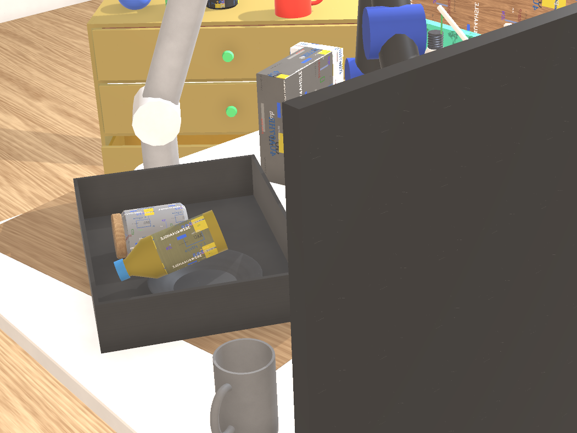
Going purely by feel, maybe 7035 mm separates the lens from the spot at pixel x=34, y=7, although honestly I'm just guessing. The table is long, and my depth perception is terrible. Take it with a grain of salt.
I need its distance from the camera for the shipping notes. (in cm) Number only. 508.6
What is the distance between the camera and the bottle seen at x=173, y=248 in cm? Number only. 149.6
